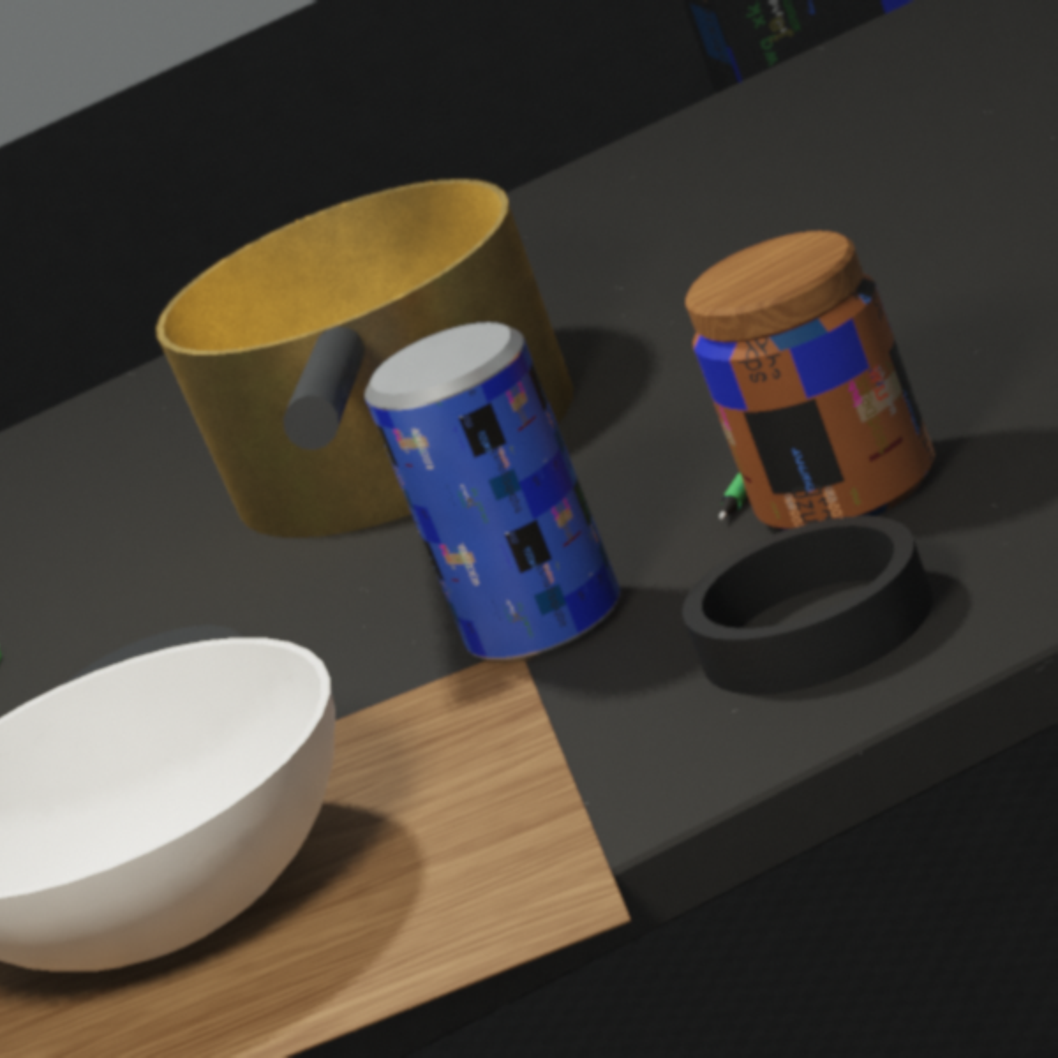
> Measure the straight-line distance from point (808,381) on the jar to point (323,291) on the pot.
0.4 meters
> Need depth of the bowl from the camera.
1.58 meters
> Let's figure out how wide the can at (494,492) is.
0.06 meters
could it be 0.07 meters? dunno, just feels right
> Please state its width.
0.06 meters
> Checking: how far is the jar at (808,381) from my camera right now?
1.57 meters
